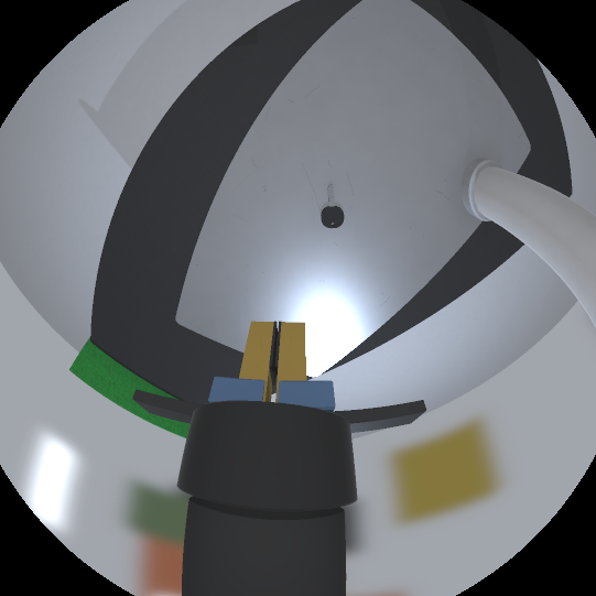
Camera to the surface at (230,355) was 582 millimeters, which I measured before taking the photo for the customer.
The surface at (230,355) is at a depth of 582 millimeters.
